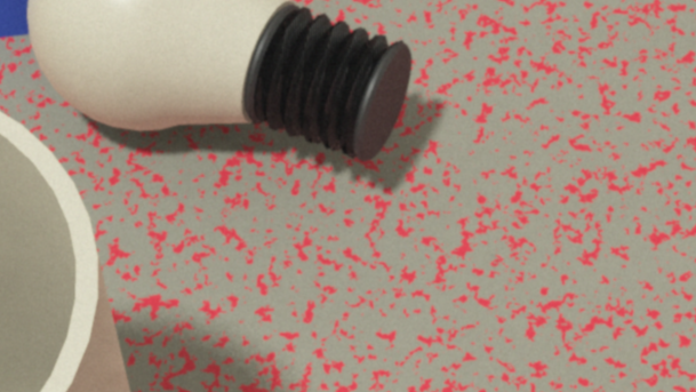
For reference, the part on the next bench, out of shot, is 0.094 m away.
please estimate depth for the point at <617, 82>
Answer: 0.429 m.
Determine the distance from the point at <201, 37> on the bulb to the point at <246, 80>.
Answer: 0.012 m.
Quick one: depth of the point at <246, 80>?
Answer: 0.395 m.
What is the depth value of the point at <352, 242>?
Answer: 0.408 m.
